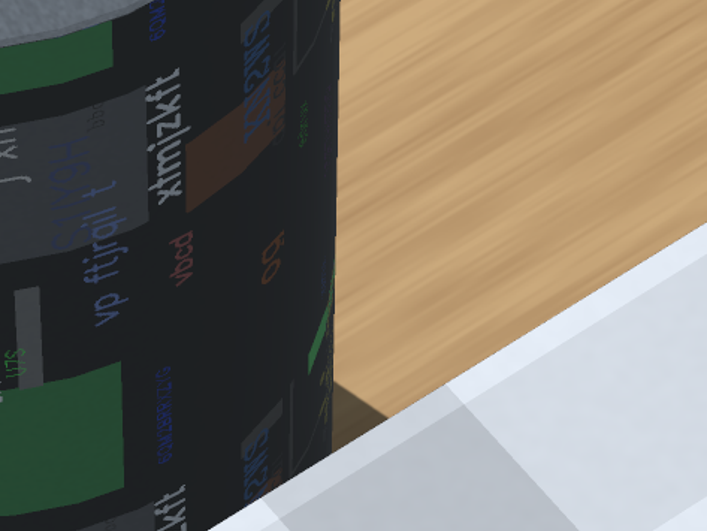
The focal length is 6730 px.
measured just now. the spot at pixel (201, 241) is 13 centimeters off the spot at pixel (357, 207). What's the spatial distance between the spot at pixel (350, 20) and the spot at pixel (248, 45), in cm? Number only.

16.7

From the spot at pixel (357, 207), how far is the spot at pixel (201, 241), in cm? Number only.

13

